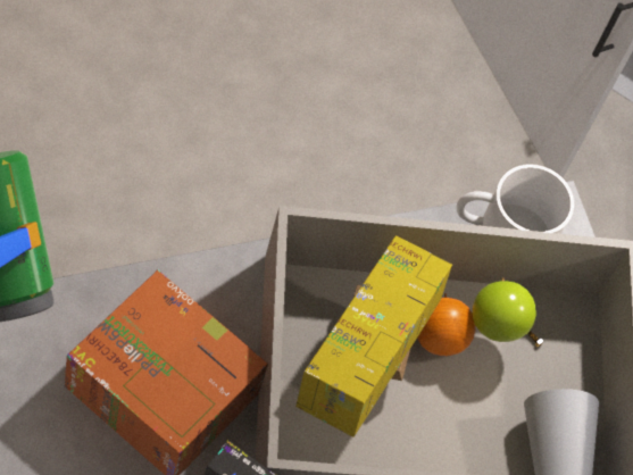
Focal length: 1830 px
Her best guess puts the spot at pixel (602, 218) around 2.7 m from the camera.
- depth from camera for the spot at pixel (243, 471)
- 1.77 m
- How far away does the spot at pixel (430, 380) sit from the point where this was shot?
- 2.03 m
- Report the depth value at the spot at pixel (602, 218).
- 3.25 m
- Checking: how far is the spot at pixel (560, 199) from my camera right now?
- 2.09 m
